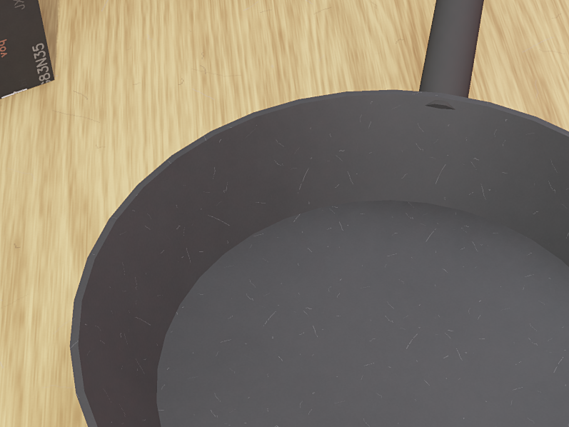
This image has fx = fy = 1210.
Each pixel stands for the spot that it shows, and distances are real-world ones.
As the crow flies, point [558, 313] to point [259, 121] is 147 millimeters.
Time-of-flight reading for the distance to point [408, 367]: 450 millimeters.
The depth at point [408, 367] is 450 millimeters.
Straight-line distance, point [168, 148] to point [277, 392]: 143 millimeters.
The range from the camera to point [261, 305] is 471 millimeters.
